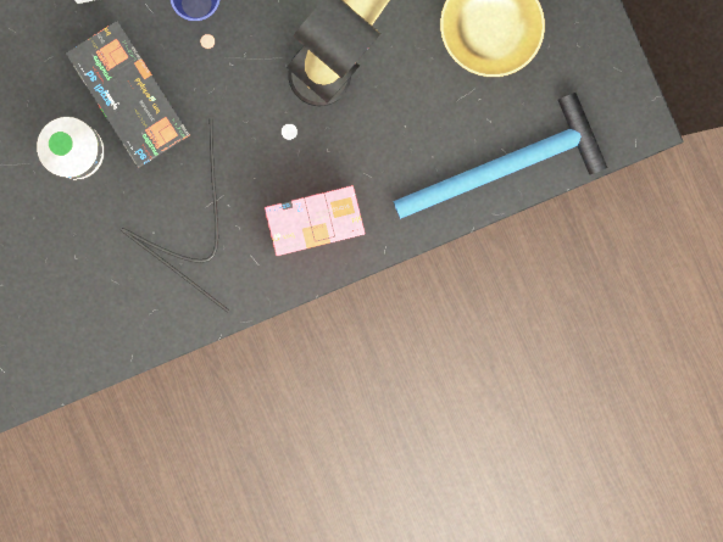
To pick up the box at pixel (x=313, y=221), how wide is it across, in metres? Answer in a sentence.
That'd be about 0.06 metres.
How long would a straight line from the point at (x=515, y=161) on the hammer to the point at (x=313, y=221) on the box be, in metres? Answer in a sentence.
I get 0.29 metres.
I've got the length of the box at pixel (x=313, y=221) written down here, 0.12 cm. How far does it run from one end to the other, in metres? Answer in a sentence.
That 0.12 cm doesn't fit this picture. I'd estimate 0.12 metres.
